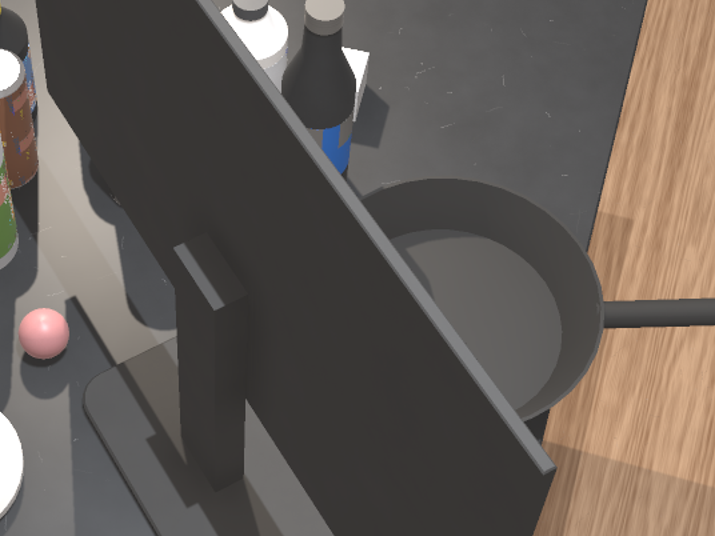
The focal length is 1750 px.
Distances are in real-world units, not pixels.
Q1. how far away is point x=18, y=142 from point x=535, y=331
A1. 45.4 centimetres

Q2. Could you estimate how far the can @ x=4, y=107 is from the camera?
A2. 139.2 centimetres

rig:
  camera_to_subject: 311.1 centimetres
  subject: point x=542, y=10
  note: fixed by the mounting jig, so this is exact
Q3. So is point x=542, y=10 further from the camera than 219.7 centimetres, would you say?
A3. yes

